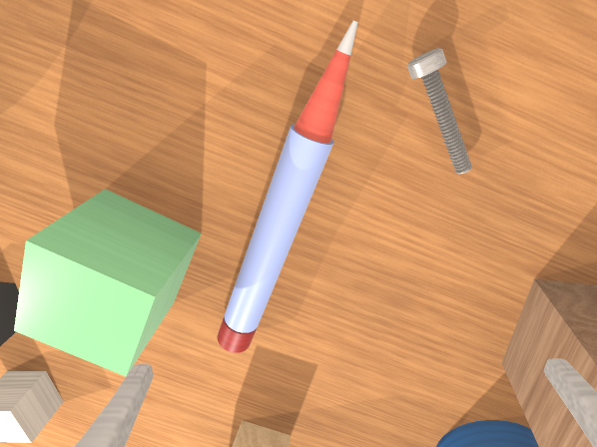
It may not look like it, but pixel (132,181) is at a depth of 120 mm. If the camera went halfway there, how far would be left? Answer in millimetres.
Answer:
60
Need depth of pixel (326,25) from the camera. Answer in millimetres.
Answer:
93
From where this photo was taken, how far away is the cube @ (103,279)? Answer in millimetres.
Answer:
96
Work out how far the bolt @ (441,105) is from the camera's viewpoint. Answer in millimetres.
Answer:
93
